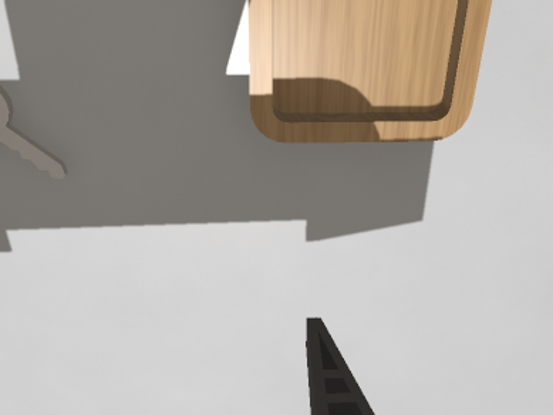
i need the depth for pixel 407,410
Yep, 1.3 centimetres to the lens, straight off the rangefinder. Roughly 24.9 centimetres. The 1.3 centimetres figure must have the wrong number or unit.
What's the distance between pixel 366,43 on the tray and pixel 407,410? 16.6 centimetres
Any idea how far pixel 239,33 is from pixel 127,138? 5 centimetres
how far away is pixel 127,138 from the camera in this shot 18.2 centimetres
